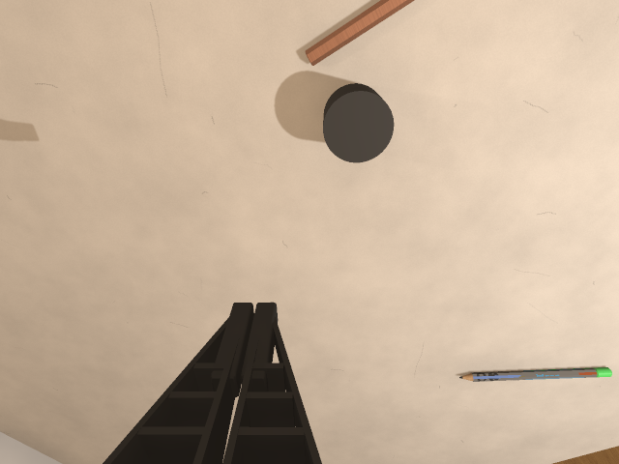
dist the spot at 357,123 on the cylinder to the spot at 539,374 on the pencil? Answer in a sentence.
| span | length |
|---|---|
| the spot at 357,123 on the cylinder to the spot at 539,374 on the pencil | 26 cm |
Between the spot at 357,123 on the cylinder and the spot at 539,374 on the pencil, the distance is 26 cm.
